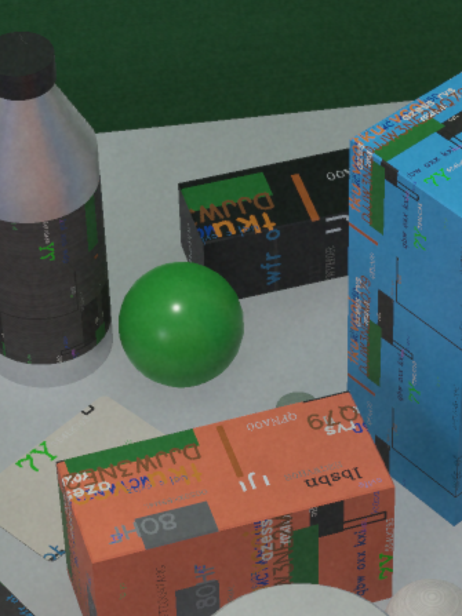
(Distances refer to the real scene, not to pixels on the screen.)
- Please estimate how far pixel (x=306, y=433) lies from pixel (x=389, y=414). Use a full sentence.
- The vector from pixel (x=306, y=433) to pixel (x=389, y=414) has a length of 0.063 m.
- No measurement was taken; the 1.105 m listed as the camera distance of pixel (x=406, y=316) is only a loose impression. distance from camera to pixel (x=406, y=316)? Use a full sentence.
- Seen from the camera, pixel (x=406, y=316) lies at a depth of 1.057 m.
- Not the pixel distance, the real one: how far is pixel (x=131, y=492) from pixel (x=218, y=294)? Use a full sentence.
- Measured in 3D, the distance from pixel (x=131, y=492) to pixel (x=218, y=294) is 0.142 m.
